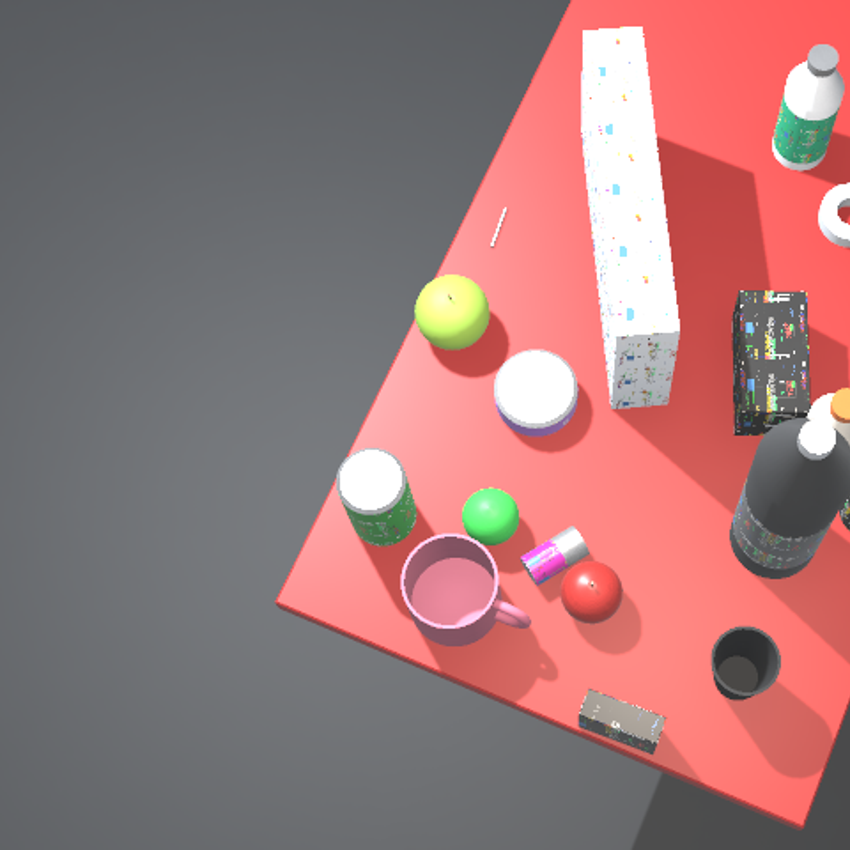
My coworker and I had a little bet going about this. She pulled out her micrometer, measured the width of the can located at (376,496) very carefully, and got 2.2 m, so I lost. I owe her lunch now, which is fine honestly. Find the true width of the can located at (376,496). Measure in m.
Roughly 0.06 m. The 2.2 m figure must have the wrong number or unit.
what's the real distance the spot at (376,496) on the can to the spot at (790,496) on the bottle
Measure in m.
approx. 0.39 m
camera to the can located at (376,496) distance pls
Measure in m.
approx. 1.54 m
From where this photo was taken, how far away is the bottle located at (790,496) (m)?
approx. 1.41 m
